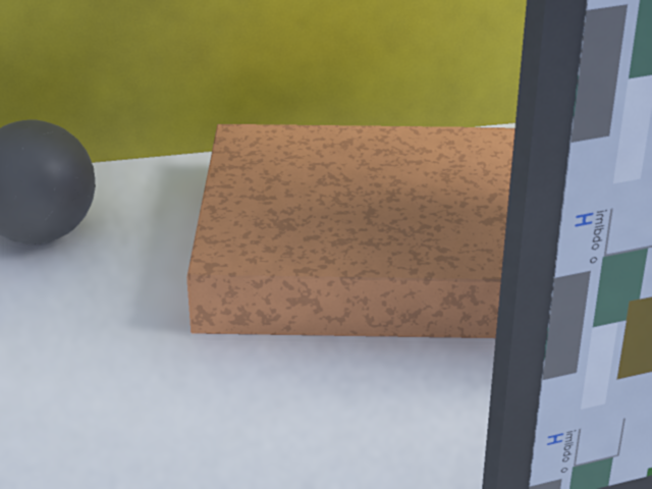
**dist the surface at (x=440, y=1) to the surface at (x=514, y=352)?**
About 380 mm, straight-line.

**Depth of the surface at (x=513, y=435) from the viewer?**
Estimated at 316 mm.

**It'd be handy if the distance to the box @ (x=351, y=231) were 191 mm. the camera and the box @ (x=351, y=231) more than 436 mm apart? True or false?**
true

